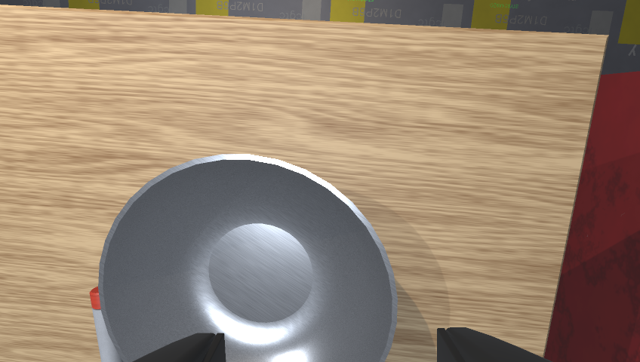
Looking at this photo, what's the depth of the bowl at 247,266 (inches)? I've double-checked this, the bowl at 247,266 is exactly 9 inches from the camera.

9 inches

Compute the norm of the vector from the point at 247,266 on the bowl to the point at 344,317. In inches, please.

2.4 inches

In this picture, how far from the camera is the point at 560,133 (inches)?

8 inches

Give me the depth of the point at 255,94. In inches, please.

8.3 inches

